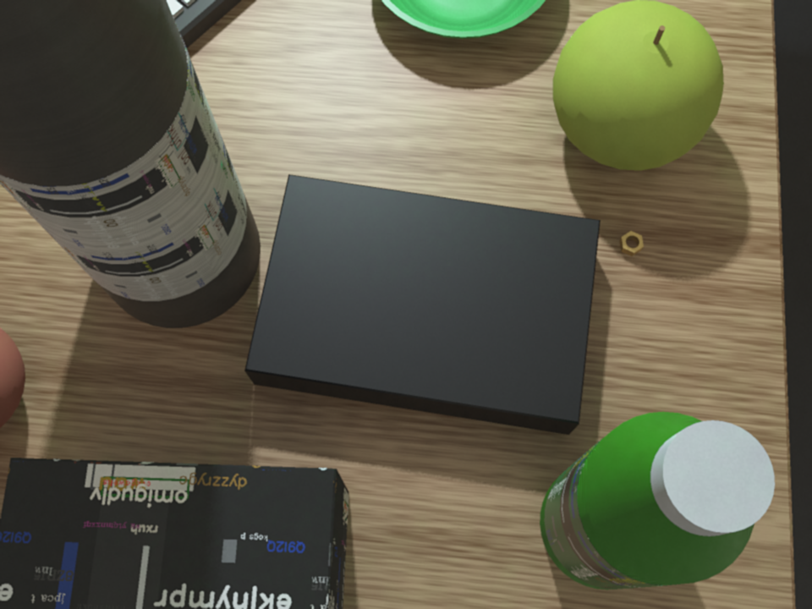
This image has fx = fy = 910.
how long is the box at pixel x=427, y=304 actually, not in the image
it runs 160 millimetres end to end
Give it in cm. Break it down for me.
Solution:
Real size ≈ 16.0 cm (given)
So the length is 16.0 cm.
